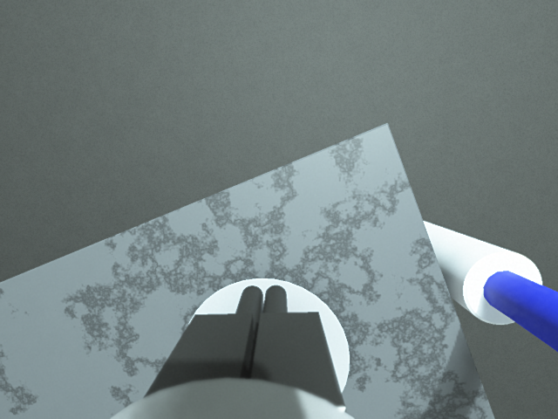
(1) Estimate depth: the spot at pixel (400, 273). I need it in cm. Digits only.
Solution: 36.9
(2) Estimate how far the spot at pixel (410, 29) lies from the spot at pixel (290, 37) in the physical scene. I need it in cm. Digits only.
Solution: 44
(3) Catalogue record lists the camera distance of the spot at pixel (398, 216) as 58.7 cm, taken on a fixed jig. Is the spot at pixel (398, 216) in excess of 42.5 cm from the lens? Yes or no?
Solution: yes
